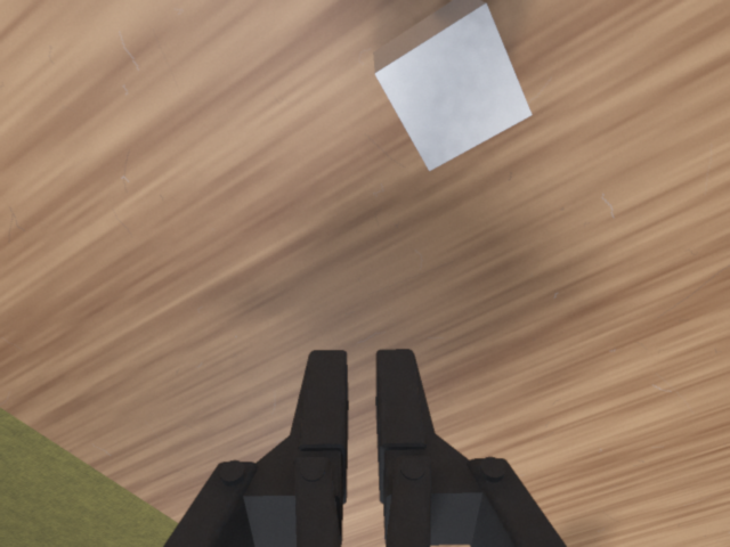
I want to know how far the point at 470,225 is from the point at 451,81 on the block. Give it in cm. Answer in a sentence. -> The 3D distance between the point at 451,81 on the block and the point at 470,225 comes to 6 cm.
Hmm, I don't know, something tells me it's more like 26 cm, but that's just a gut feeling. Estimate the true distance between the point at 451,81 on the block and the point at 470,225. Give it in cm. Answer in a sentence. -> The direct distance between the point at 451,81 on the block and the point at 470,225 works out to 6 cm.
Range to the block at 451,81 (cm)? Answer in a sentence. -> Along the camera's viewing axis, the block at 451,81 is 11 cm out.
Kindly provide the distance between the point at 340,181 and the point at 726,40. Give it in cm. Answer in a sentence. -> The segment joining the point at 340,181 and the point at 726,40 has a length of 11.1 cm.
